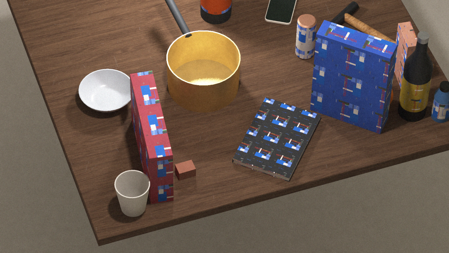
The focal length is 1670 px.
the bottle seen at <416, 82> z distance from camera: 4.38m.
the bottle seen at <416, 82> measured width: 0.07m.
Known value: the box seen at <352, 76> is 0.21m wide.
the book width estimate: 0.16m.
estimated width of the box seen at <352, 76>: 0.21m.
